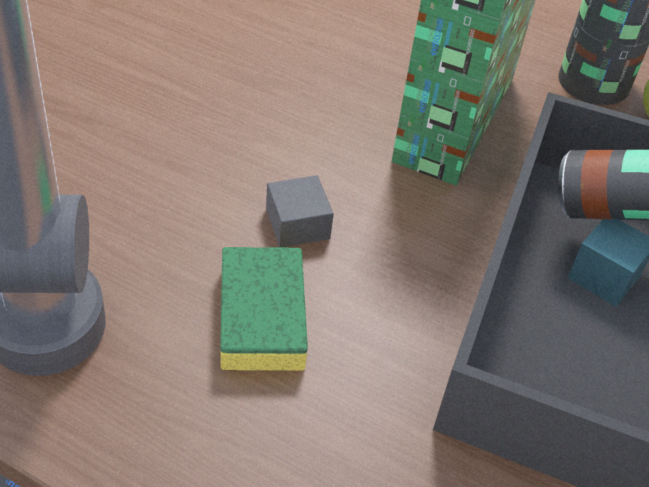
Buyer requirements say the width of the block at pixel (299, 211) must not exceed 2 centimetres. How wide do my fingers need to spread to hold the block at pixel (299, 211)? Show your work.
Distance from the camera ≈ 75.5 cm
Opposite edges: (268, 216), (329, 206)
Span in pixels = √((329 - 268)² + (216 - 206)²) = 62 px
Focal length ≈ 940 px
True span = distance from the camera · span in pixels / focal length = 75.5 · 62 / 940 = 5.0 cm
